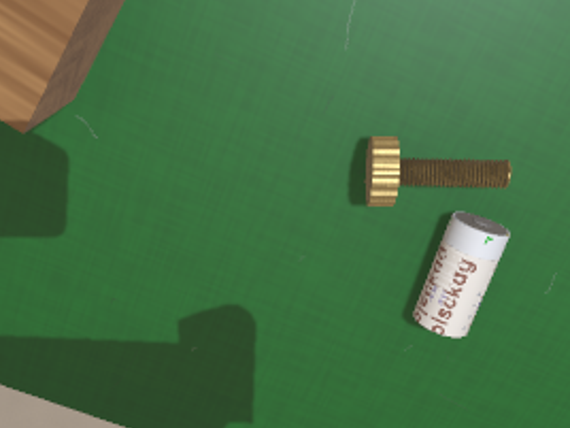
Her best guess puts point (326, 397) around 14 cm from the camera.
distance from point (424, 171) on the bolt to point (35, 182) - 16.9 cm
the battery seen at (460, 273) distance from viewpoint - 32.1 cm
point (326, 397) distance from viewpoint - 36.9 cm
